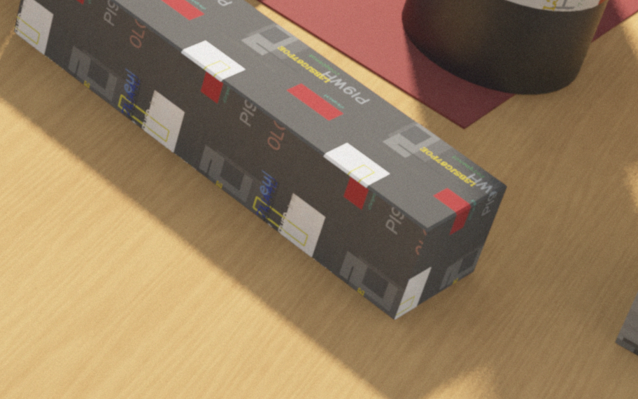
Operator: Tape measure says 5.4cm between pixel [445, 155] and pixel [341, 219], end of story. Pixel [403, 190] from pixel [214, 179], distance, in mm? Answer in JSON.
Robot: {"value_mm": 94}
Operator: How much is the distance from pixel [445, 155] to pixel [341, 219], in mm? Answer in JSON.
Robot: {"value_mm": 54}
